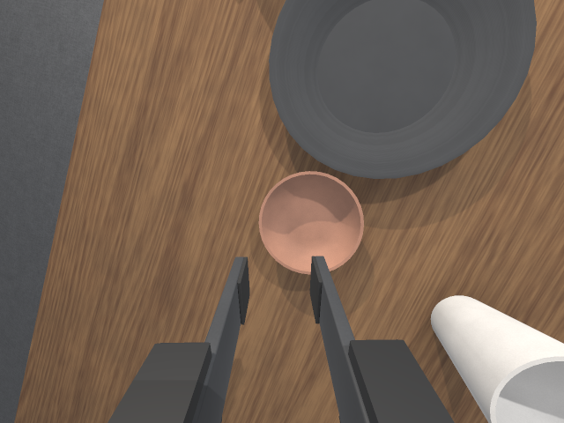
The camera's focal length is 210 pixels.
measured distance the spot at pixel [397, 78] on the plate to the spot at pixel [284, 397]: 0.38 m
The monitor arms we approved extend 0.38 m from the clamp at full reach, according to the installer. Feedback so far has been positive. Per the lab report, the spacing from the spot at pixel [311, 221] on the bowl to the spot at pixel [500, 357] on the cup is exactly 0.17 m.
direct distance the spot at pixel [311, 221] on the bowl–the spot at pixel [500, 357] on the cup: 0.17 m
